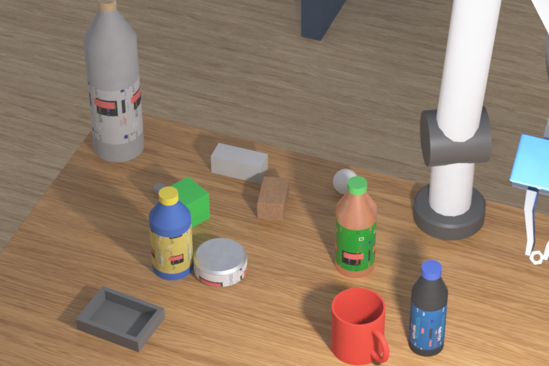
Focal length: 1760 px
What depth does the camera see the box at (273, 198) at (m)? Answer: 2.9 m
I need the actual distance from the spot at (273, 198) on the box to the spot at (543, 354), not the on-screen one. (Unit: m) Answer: 0.52 m
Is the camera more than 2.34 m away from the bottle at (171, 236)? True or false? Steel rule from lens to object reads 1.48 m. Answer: False
